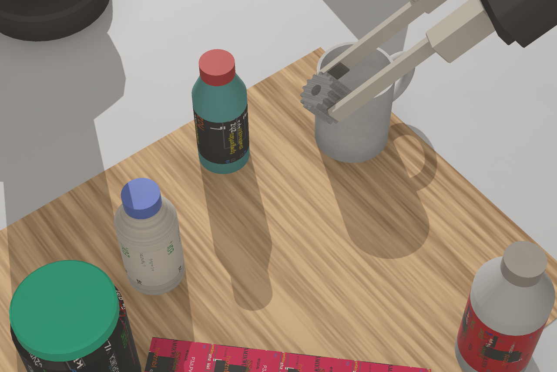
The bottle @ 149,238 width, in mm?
49

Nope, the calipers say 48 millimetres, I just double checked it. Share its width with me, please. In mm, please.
48

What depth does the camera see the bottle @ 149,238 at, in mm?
758

